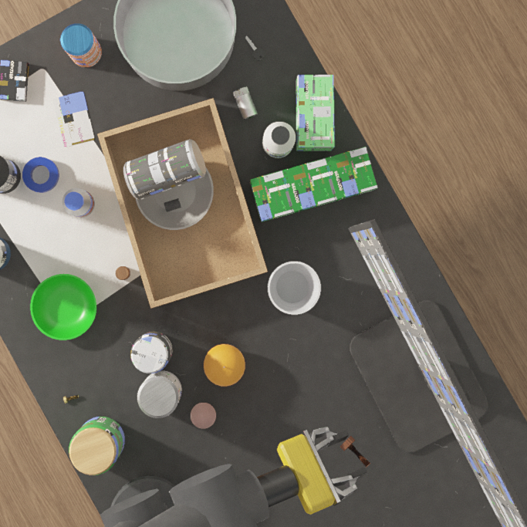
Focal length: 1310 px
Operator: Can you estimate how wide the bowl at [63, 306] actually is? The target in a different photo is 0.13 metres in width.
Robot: 0.11 metres
